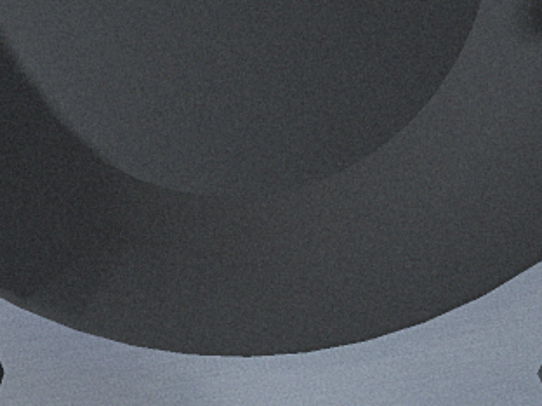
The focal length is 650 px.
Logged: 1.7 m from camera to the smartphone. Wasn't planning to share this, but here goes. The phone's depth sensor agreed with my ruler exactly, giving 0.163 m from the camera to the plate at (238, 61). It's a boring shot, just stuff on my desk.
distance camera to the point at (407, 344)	0.232 m
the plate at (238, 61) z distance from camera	0.163 m
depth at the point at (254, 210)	0.188 m
